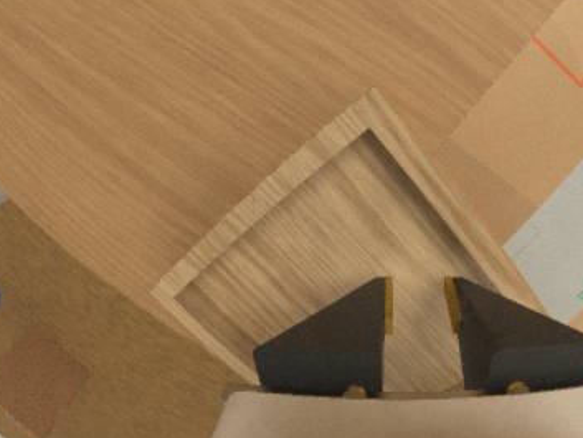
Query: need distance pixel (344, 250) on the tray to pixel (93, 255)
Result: Around 126 mm
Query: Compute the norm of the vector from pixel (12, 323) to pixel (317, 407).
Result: Around 2283 mm
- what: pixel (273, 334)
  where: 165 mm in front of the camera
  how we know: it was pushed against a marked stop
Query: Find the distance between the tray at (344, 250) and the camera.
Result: Around 140 mm
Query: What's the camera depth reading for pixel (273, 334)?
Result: 165 mm
